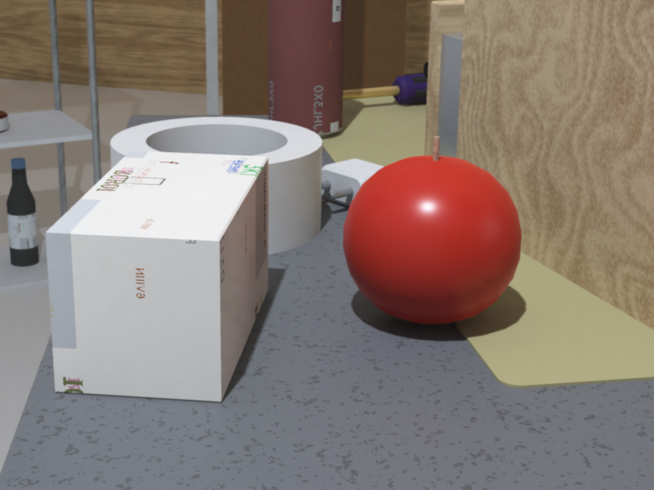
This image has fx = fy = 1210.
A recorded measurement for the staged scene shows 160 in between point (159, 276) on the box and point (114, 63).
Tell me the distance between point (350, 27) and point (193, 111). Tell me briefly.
52.3 in
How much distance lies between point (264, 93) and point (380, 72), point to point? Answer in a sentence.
It comes to 11 in.
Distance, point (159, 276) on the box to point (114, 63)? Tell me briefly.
Straight line: 160 in.
